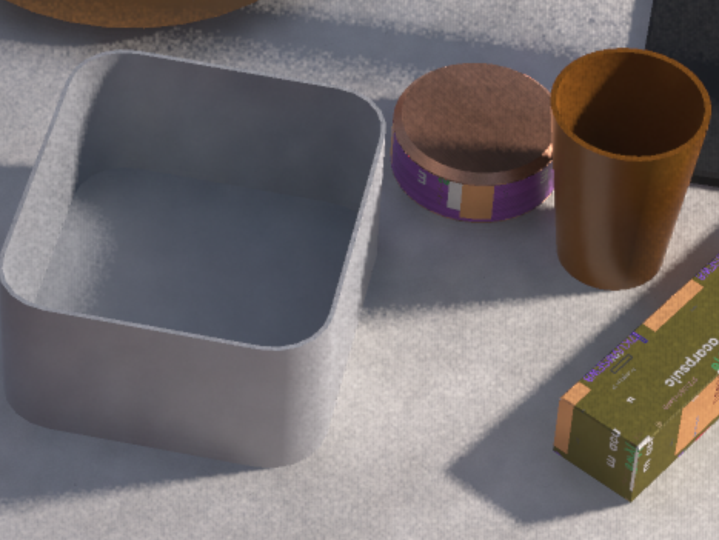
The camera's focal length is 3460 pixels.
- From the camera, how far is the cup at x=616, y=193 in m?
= 1.61
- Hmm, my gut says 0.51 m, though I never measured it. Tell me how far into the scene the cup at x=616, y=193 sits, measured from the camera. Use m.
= 1.61
